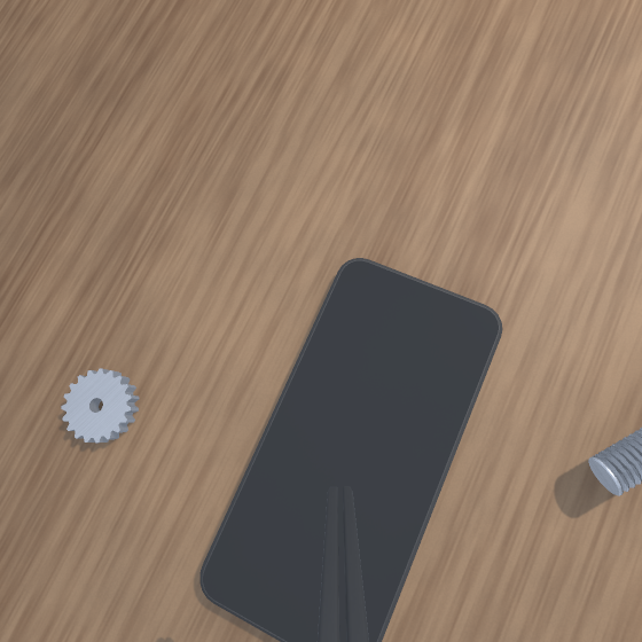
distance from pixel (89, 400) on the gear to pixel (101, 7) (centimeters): 22.2
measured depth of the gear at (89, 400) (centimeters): 21.3
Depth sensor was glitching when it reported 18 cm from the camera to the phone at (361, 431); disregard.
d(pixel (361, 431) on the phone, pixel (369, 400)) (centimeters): 1.3
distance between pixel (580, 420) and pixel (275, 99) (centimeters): 20.8
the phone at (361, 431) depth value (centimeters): 19.7
